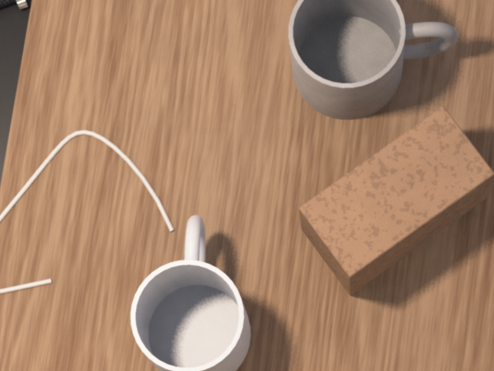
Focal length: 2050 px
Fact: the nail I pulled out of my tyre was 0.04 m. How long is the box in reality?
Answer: 0.13 m
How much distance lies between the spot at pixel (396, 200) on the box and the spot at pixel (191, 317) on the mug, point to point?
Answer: 0.17 m
